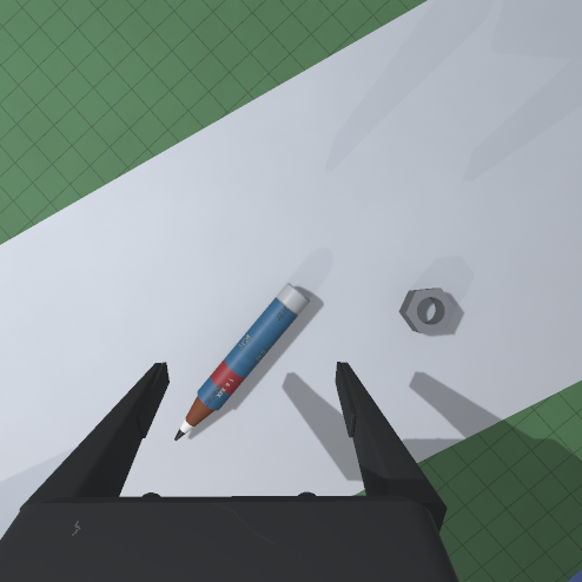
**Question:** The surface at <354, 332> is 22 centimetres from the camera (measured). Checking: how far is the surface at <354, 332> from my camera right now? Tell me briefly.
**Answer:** From what you told me, 22 centimetres.

